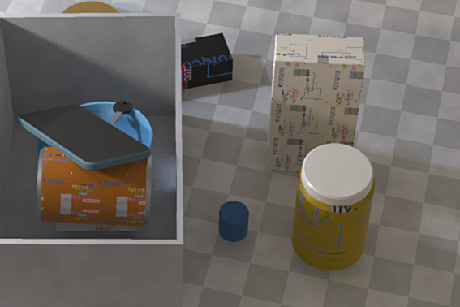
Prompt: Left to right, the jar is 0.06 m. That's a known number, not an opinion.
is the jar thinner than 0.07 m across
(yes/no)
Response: yes

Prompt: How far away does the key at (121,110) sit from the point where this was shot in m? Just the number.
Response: 1.18

